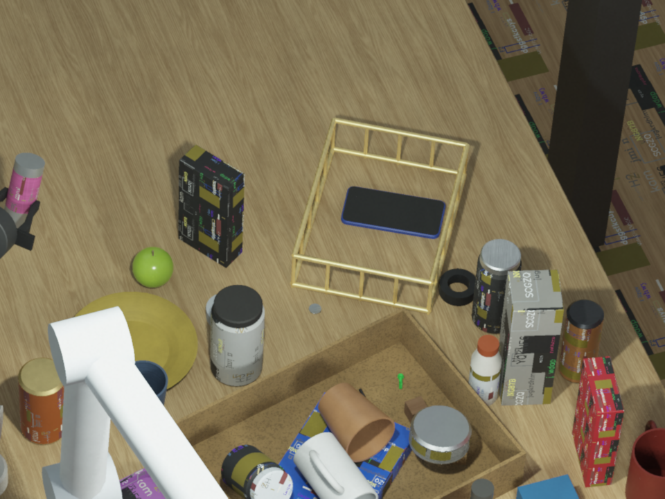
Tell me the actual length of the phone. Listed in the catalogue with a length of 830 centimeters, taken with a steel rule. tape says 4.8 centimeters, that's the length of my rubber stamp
About 15 centimeters, going by the photo. Is 830 centimeters a typo?
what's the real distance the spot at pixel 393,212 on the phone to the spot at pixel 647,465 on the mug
About 57 centimeters, straight-line.
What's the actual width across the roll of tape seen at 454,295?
Just about 5 centimeters.
